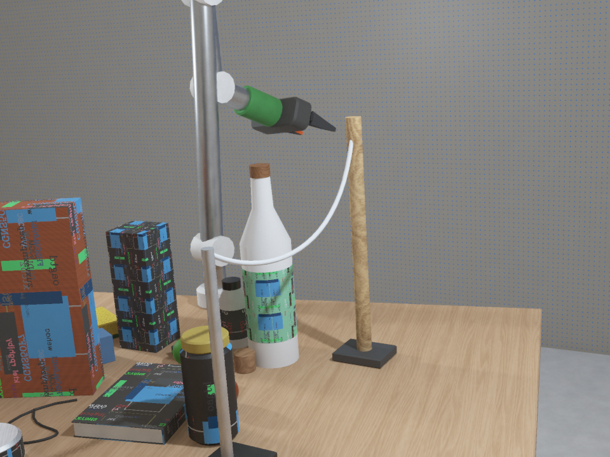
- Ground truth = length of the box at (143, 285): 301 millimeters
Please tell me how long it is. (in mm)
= 301
